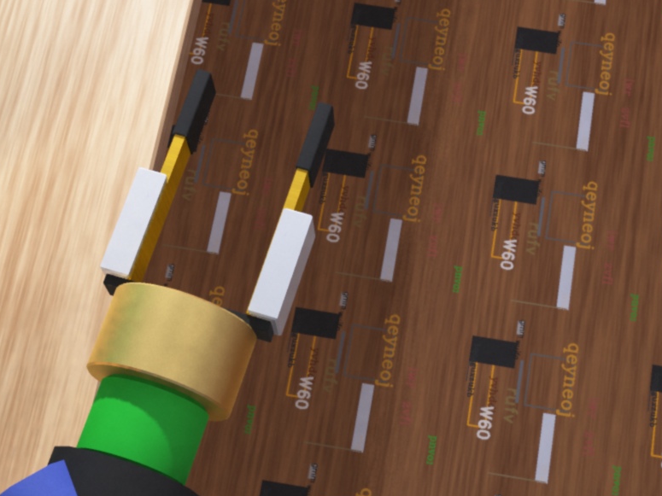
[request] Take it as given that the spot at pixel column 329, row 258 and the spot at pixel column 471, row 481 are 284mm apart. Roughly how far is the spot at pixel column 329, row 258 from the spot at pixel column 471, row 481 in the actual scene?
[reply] 284mm
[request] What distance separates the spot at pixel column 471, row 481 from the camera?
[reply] about 1537mm
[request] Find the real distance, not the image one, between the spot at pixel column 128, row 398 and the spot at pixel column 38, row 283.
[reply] about 143mm
